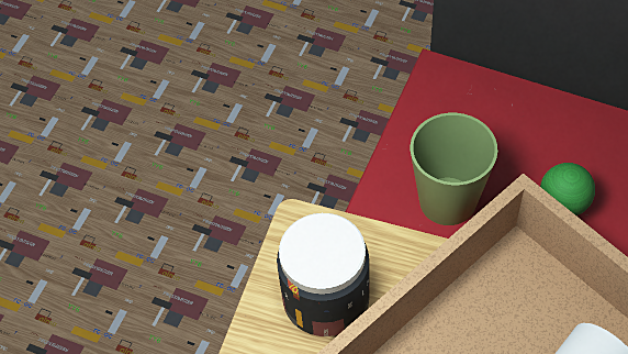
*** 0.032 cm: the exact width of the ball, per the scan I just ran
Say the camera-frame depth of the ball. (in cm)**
Around 111.2 cm.

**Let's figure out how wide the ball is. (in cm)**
It looks closer to 5.4 cm, so I'd double-check that 0.032 cm.

